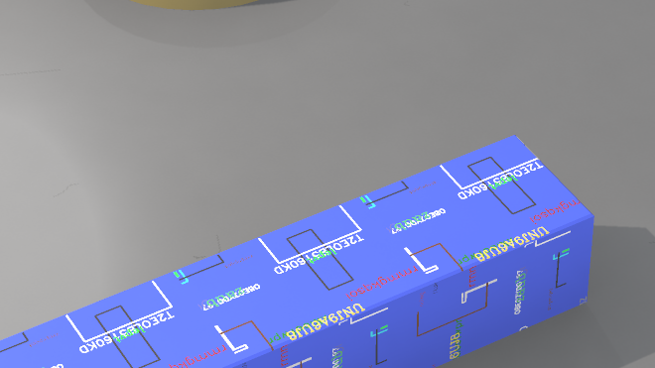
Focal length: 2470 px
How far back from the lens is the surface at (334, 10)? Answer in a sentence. The surface at (334, 10) has a depth from the camera of 0.915 m.
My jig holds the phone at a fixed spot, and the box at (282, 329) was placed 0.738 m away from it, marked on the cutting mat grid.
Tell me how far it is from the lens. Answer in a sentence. The box at (282, 329) is at a depth of 0.738 m.
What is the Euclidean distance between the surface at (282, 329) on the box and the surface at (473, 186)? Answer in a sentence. From the surface at (282, 329) on the box to the surface at (473, 186) it is 0.087 m.
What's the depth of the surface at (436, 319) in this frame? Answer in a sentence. The surface at (436, 319) sits 0.765 m from the camera.
